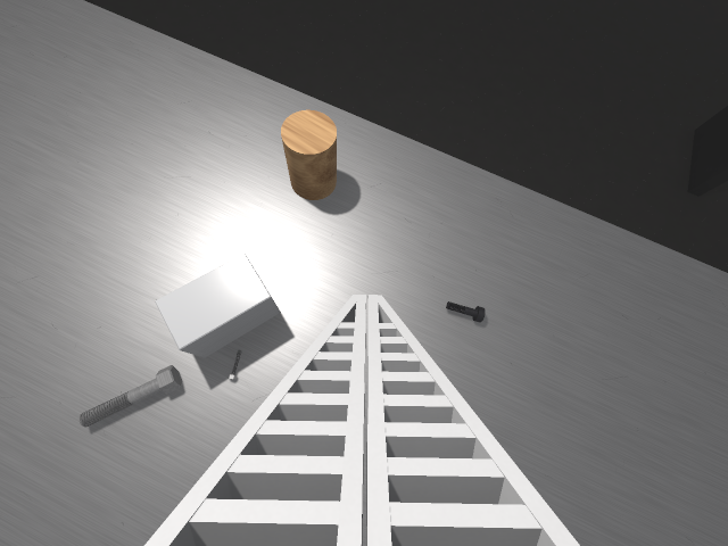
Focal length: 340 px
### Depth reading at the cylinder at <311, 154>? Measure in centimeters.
approx. 30 centimeters

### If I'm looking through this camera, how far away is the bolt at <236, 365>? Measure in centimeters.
approx. 30.1 centimeters

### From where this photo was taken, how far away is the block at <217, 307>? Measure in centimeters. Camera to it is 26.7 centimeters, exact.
26.7 centimeters

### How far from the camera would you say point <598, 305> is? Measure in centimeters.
approx. 35.5 centimeters

